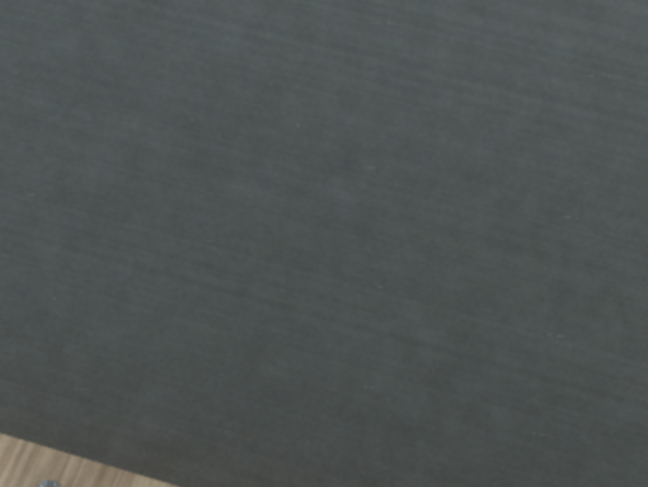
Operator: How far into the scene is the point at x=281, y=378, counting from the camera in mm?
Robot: 785 millimeters
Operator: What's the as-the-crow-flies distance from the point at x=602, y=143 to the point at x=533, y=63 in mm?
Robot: 40 millimeters
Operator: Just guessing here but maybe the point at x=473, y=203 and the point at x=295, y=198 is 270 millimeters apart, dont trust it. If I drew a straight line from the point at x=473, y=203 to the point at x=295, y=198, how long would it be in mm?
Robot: 74 millimeters
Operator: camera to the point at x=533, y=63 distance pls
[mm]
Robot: 580 millimeters
